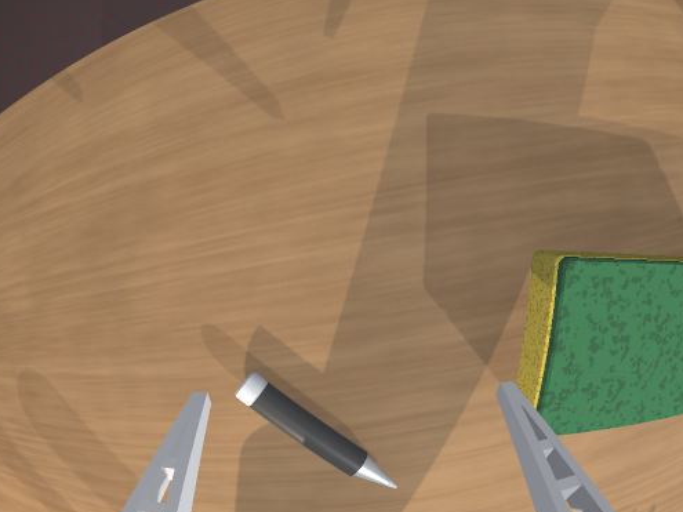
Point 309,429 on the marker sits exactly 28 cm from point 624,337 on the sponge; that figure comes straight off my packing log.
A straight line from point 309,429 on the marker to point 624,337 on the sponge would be 28 cm long.
